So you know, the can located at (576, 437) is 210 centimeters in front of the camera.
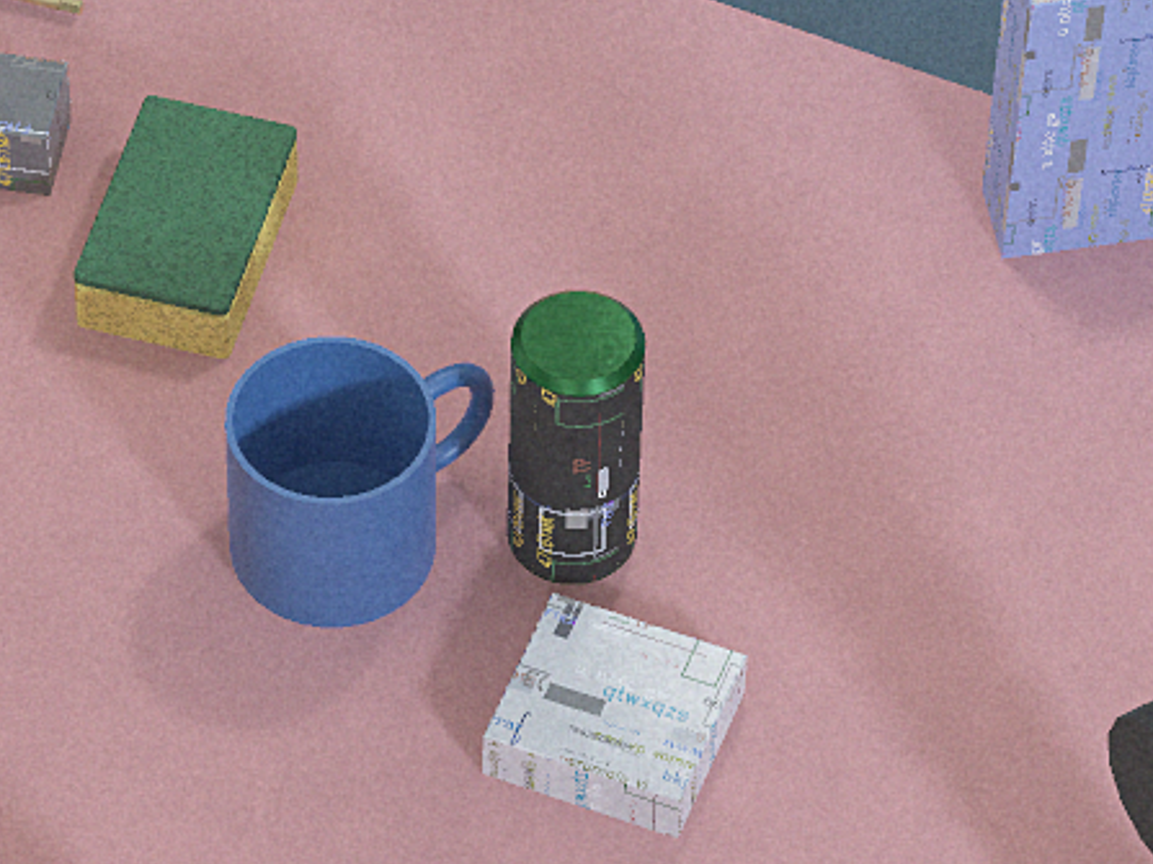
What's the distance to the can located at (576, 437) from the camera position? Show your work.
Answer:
Distance from the camera ≈ 210.0 cm, as given
No estimate is needed, so the answer is 210.0 cm.
